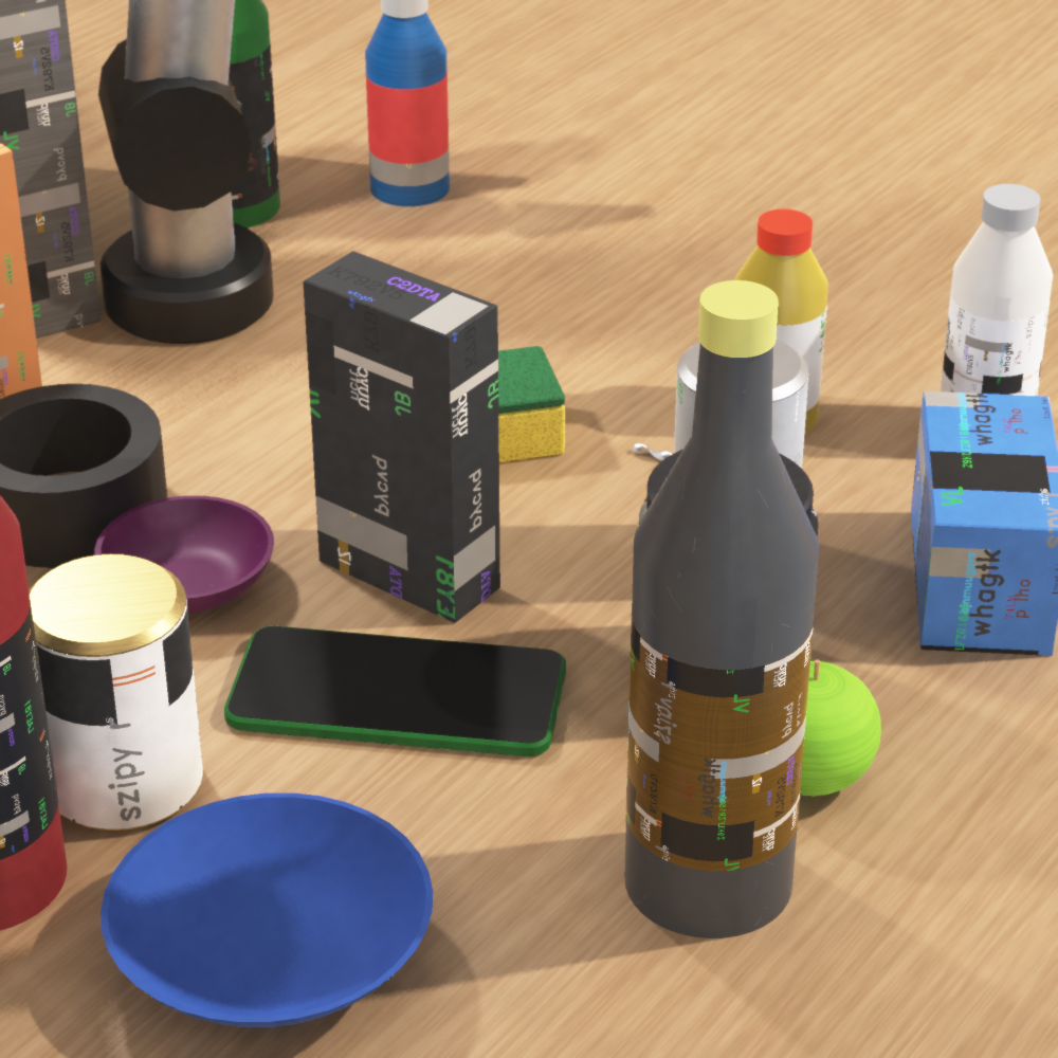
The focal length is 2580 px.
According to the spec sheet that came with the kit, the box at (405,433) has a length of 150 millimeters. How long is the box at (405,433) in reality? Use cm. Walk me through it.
True size ≈ 15.0 cm (from the question)
Answer: 15.0 cm
